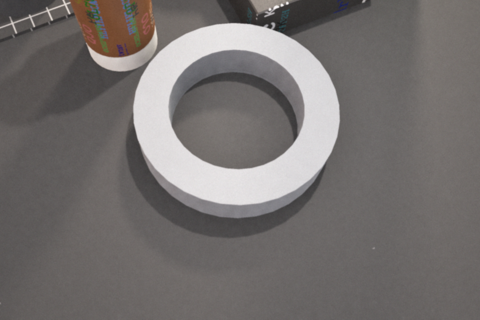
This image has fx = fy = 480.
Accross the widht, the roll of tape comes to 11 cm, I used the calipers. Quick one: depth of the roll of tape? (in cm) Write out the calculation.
True span = 11.0 cm, as given
Edge pixels: (139, 144), (336, 95)
Span in the image = sqrt((336 - 139)^2 + (144 - 95)^2) = 203 px
Distance = focal length * true span / span in the image = 480 * 11.0 / 203 = 26.0 cm
